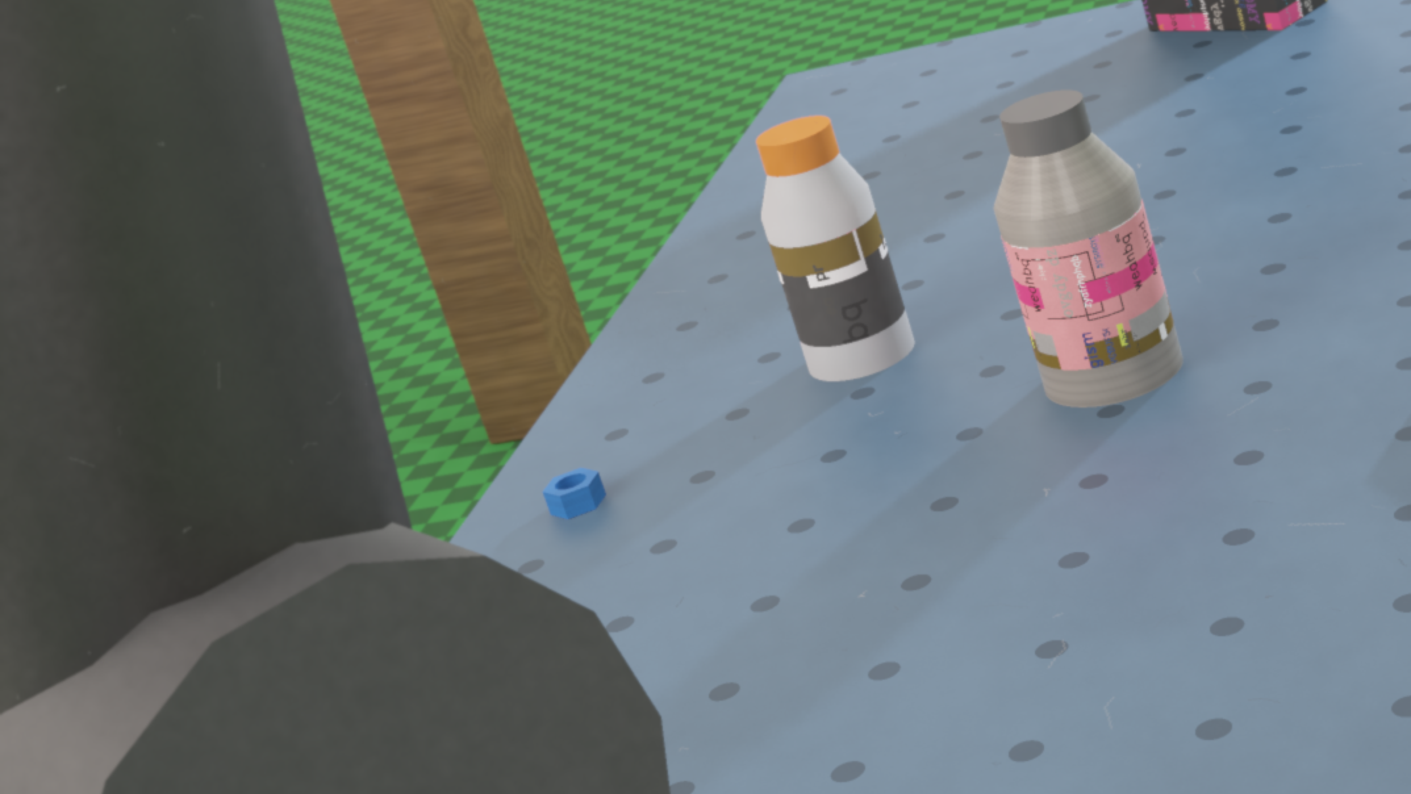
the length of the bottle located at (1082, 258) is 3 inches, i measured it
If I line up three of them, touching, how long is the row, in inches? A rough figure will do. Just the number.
9
